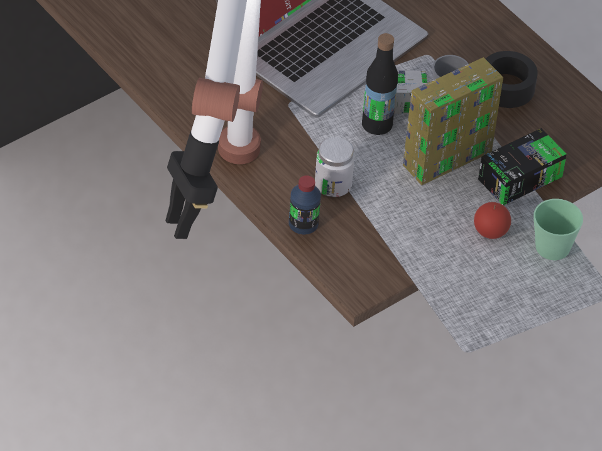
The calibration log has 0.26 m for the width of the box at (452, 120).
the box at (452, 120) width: 0.26 m
